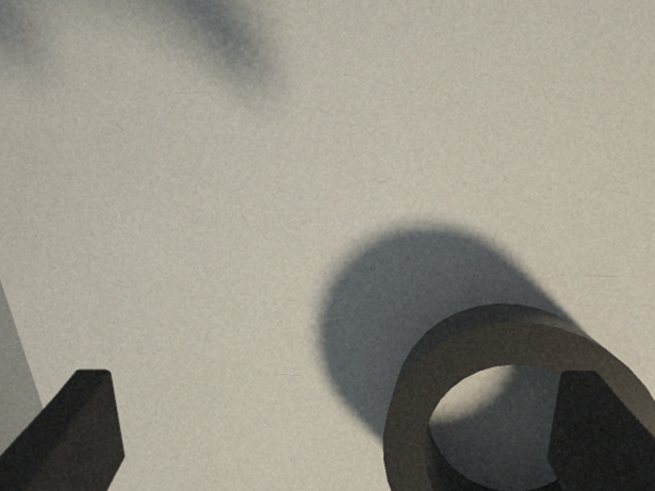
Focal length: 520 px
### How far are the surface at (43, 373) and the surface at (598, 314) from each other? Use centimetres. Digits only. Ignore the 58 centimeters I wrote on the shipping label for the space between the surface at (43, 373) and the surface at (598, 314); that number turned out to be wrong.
31

